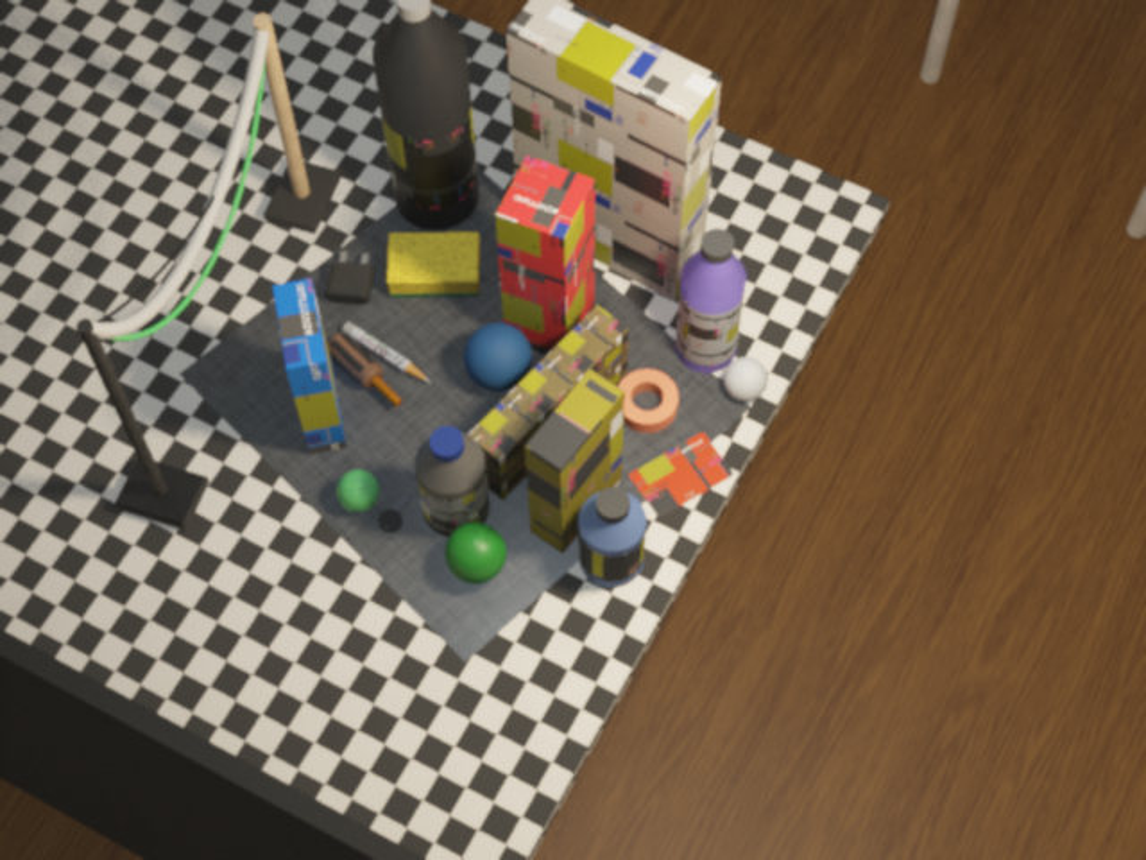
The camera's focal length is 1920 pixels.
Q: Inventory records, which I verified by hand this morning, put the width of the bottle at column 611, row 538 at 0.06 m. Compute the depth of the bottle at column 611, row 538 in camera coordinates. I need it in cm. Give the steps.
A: Physical size ≈ 6.0 cm (given)
Opposite edges: (579, 537), (643, 537)
Apparent size = 643 - 579 = 64 px
Depth = focal length × physical size / apparent size = 1920 × 6.0 / 64 = 180.0 cm
